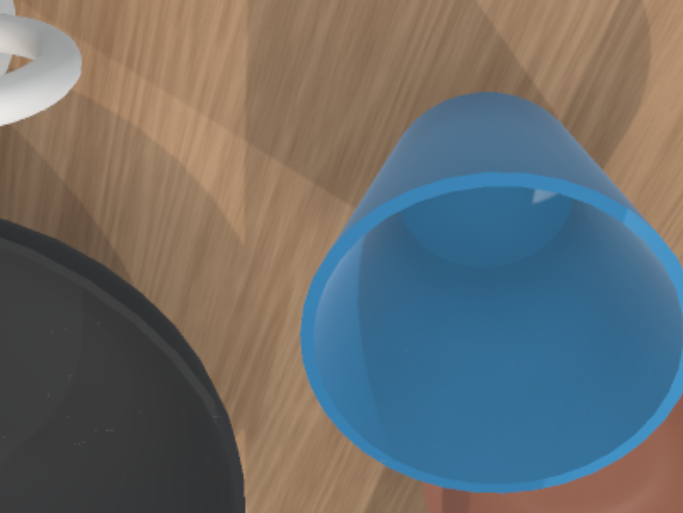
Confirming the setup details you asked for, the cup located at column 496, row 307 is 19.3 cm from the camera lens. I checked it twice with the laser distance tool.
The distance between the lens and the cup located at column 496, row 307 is 19.3 cm.
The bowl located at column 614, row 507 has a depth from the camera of 24.2 cm.
